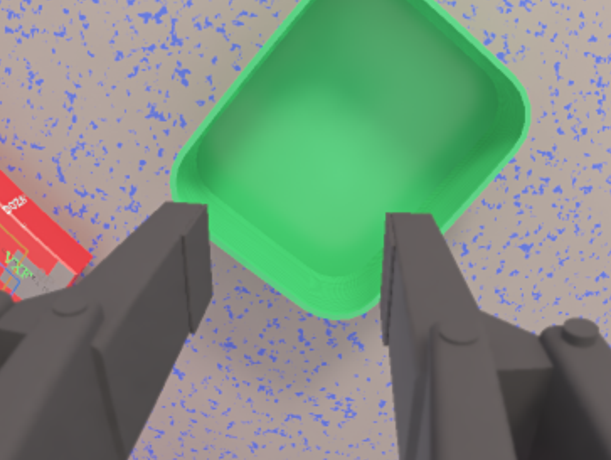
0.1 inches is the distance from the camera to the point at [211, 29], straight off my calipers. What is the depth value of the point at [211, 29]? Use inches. About 8.2 inches, going by the photo. Is 0.1 inches a typo?
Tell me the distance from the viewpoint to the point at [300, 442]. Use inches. The point at [300, 442] sits about 11.1 inches away.
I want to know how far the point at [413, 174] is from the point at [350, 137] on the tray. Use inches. Just about 1.2 inches.
